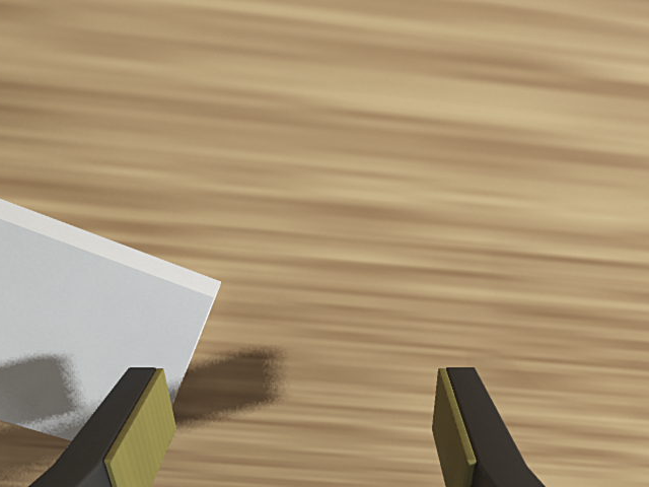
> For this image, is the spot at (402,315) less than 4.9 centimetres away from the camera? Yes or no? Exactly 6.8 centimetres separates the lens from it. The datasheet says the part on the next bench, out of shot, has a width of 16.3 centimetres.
No
